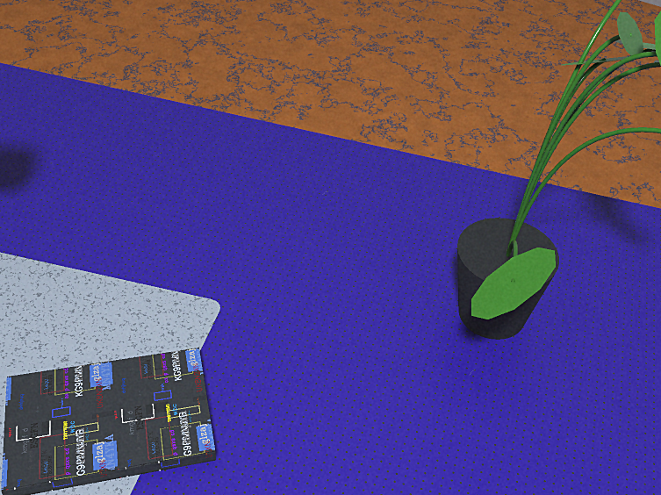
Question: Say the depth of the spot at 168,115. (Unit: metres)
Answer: 1.12 meters

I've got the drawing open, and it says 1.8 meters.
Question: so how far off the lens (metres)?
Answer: 1.8 meters

